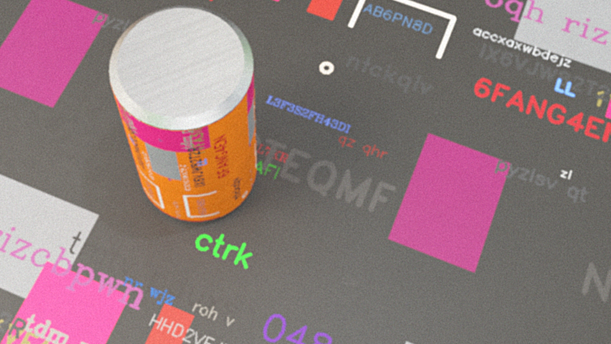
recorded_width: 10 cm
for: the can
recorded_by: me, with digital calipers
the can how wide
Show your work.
Physical span ≈ 10.0 cm (your figure)
Answer: 10.0 cm
